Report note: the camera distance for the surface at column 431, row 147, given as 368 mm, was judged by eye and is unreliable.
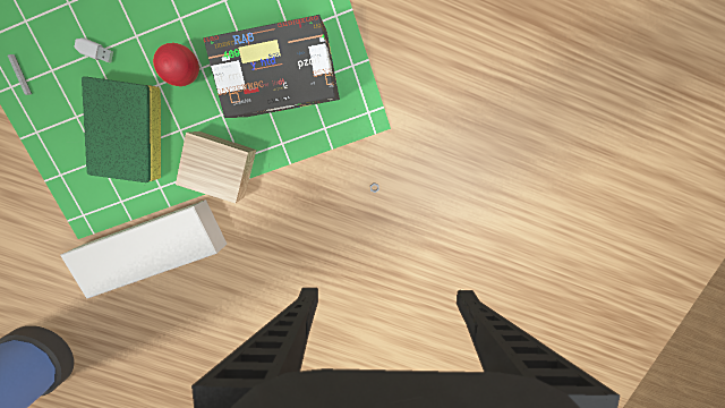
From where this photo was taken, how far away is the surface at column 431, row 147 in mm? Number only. 383
